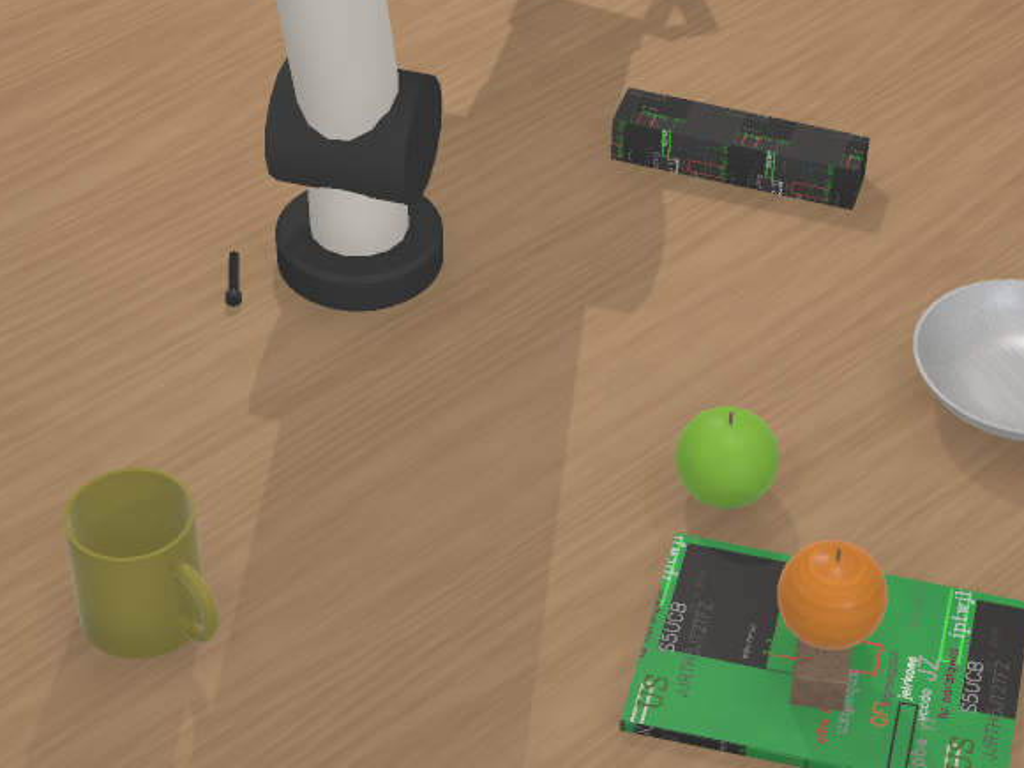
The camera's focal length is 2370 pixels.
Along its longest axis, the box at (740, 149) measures 0.21 meters.
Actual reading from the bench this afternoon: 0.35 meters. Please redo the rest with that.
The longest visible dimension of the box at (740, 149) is 0.35 meters.
